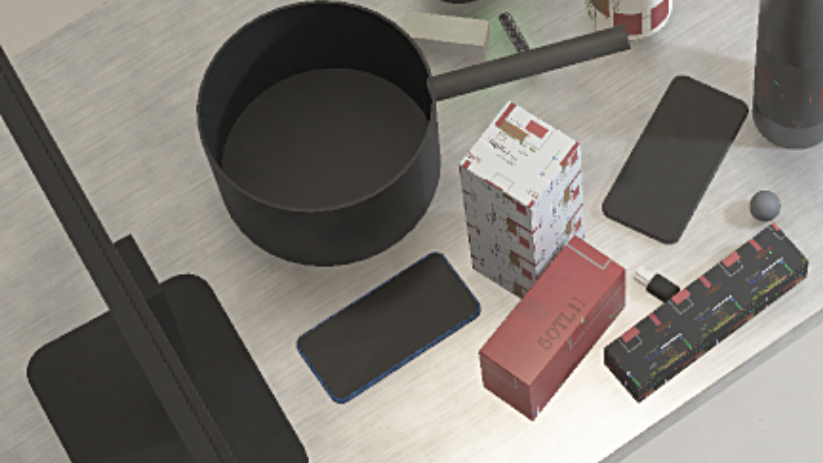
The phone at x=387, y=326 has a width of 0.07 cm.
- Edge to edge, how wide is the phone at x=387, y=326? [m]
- 0.07 cm can't be right. It looks like about 0.07 metres.
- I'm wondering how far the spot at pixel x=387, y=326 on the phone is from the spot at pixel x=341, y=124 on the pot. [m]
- 0.2 metres.
